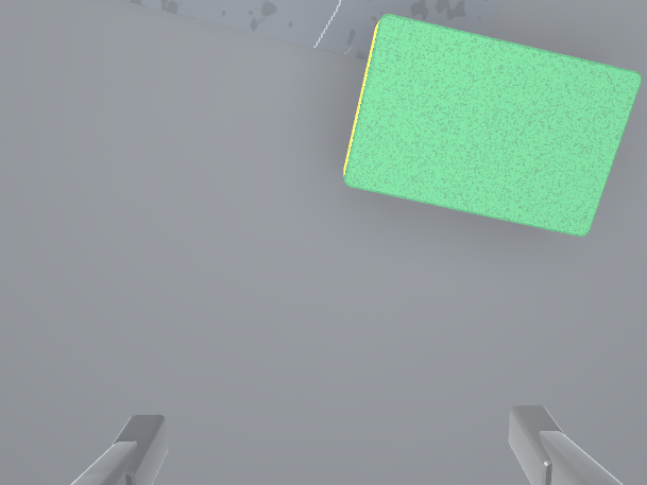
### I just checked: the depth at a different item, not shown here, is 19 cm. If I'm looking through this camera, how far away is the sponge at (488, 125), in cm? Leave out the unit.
22

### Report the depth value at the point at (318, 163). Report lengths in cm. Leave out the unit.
26

